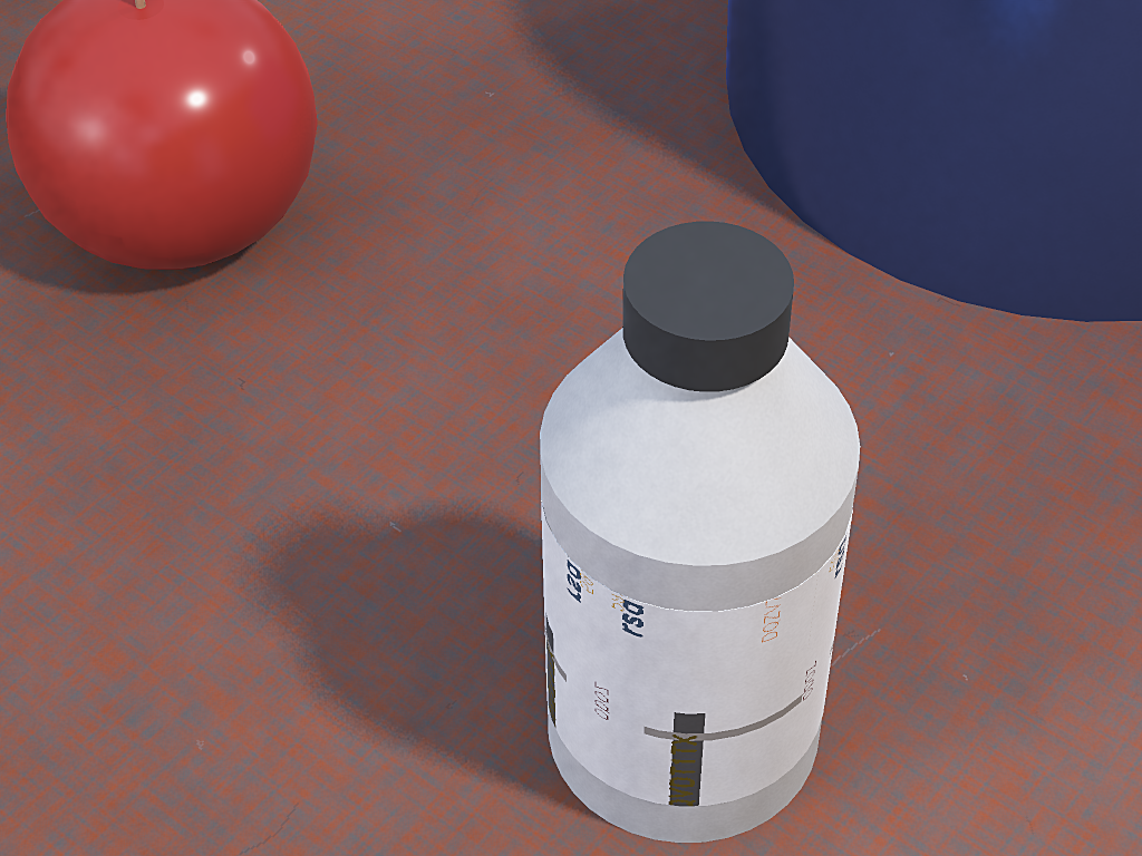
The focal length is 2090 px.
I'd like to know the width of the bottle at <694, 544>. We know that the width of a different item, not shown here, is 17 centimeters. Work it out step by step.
Distance ≈ 40.1 cm
Opposite edges: (542, 531), (849, 531)
Apparent size = 849 - 542 = 307 px
Real size = distance · apparent size / focal length = 40.1 · 307 / 2090 = 5.9 cm
